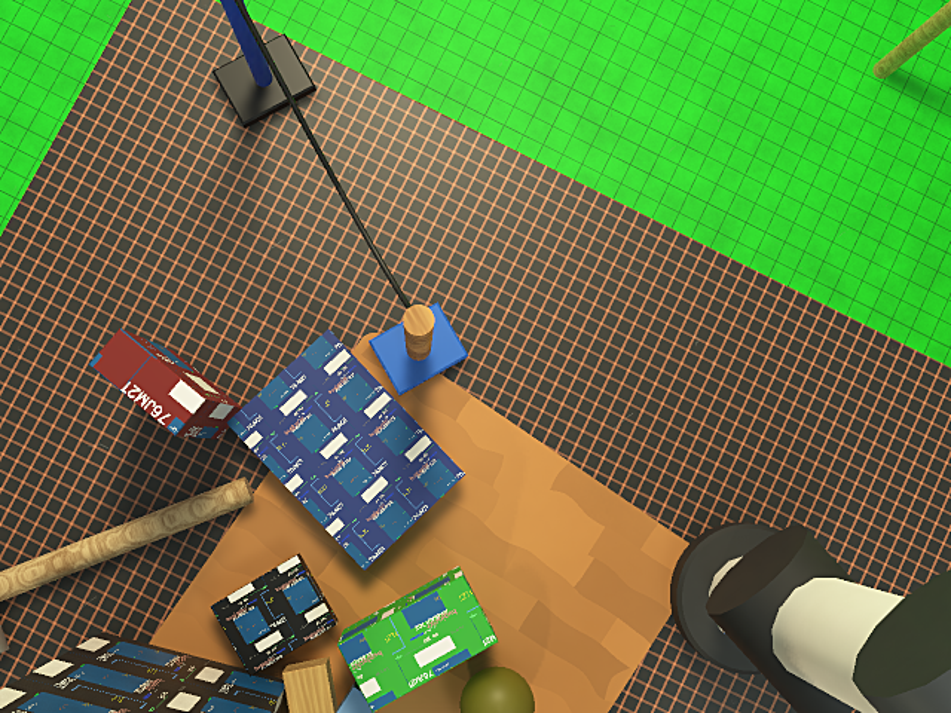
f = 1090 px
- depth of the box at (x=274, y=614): 0.972 meters
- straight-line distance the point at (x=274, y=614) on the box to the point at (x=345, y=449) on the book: 0.16 meters
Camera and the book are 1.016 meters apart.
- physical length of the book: 0.188 meters
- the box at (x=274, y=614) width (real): 0.093 meters
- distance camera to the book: 1.016 meters
